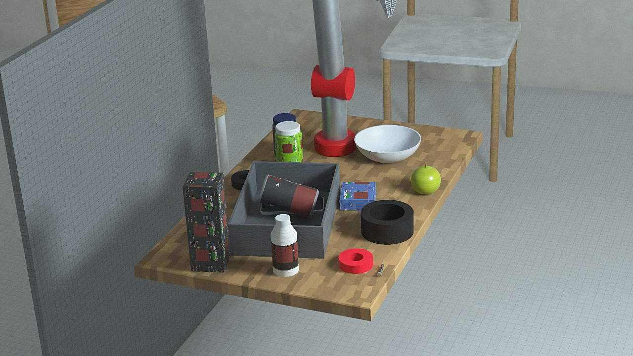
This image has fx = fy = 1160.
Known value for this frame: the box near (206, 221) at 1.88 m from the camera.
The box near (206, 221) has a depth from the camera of 1.88 m.
